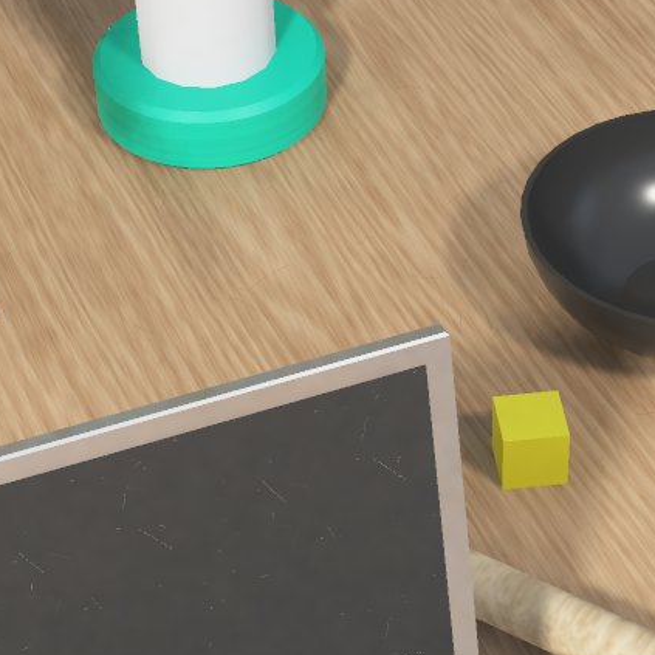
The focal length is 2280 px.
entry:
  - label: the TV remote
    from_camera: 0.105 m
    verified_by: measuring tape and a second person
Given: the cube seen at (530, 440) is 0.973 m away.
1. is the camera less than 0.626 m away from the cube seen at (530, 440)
Nope.
